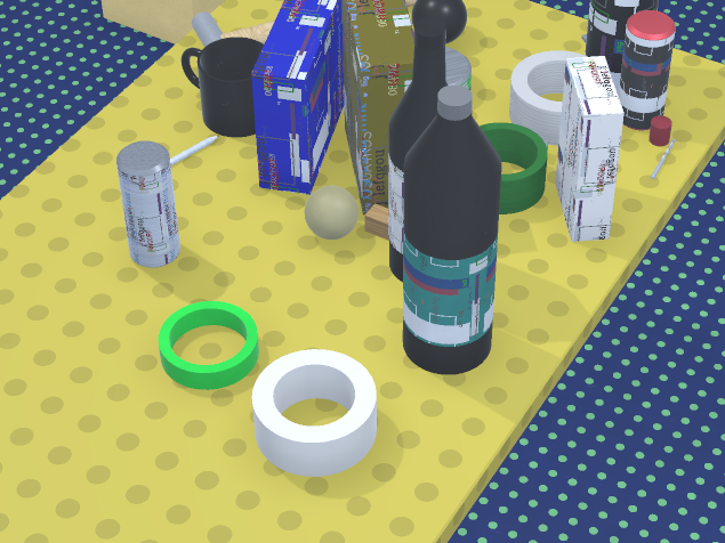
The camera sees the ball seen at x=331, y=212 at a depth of 1.8 metres.
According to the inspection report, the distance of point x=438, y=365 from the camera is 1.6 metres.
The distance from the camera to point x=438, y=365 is 1.6 metres.
